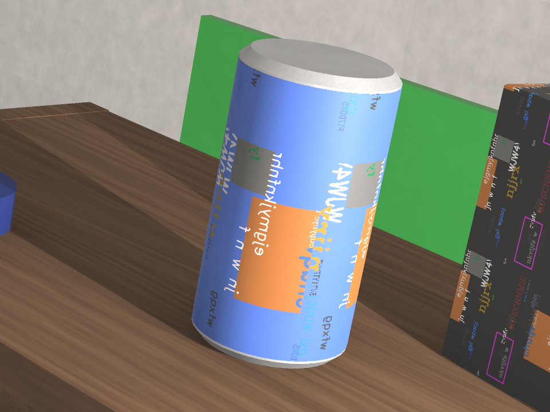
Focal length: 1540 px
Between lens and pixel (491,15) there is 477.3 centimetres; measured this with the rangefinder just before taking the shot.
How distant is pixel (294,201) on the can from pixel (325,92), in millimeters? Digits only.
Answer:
50
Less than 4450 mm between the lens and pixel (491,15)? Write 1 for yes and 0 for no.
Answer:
0
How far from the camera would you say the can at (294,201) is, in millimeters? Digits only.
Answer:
667
